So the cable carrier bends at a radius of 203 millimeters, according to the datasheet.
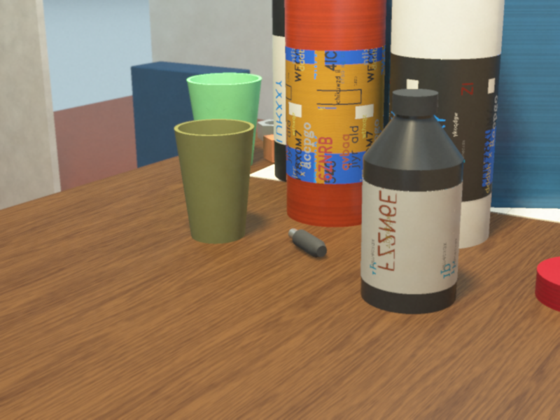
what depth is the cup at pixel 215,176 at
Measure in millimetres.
684 millimeters.

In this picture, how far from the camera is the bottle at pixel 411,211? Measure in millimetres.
548 millimeters.

